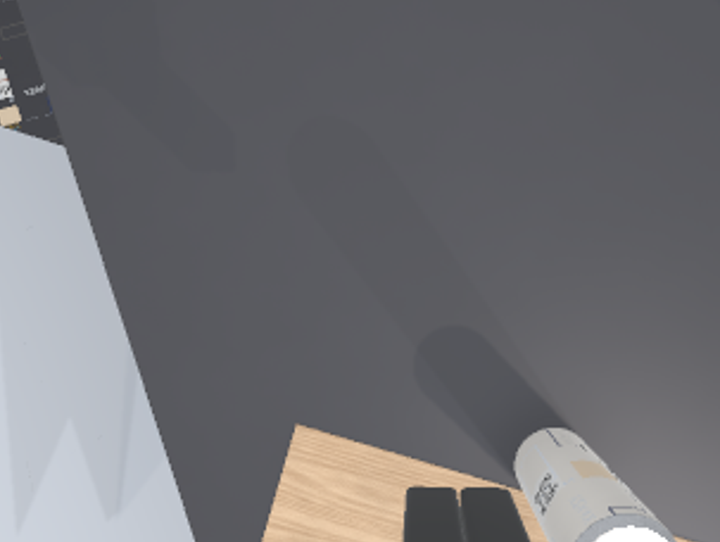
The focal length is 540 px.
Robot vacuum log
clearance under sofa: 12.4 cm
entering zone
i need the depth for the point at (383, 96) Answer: ~36.5 cm
